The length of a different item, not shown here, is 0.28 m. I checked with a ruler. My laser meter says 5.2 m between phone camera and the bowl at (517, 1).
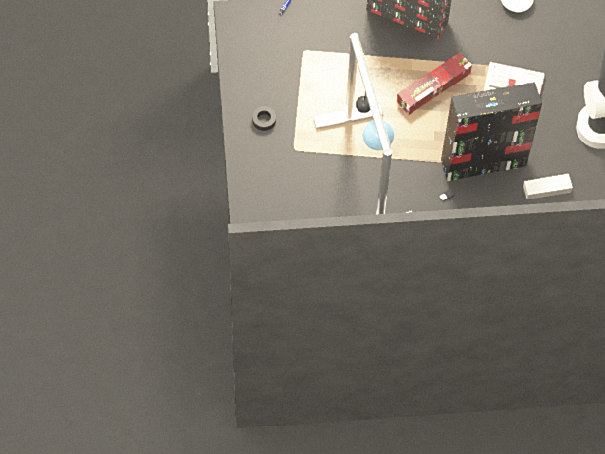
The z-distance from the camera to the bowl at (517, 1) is 5.2 m.
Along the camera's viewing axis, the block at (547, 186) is 4.93 m out.
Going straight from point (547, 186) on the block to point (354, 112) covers 0.53 m.
